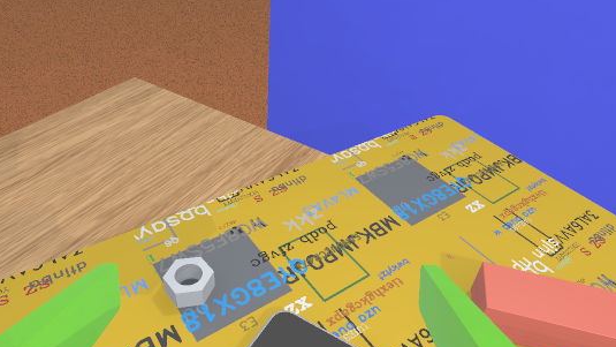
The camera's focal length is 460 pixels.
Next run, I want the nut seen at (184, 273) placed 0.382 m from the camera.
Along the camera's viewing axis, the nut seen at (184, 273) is 0.284 m out.
